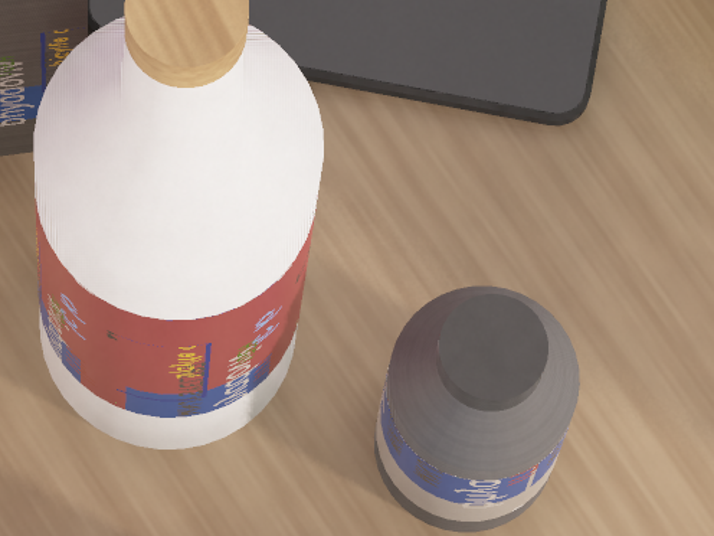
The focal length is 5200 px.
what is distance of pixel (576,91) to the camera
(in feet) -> The camera sees pixel (576,91) at a depth of 5.1 ft.
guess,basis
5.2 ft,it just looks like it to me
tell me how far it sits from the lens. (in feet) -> The z-distance from the camera to pixel (576,91) is 5.1 ft.
